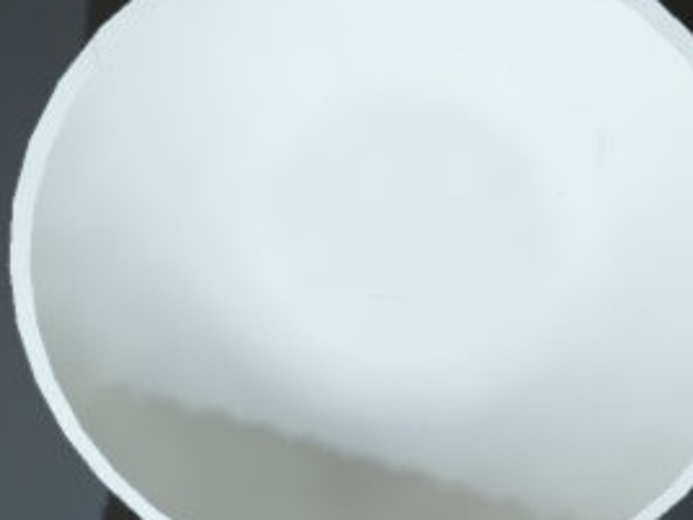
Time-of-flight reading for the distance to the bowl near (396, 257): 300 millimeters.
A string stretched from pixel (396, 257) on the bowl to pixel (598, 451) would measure 68 millimeters.
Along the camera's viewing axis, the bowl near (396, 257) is 300 millimeters out.
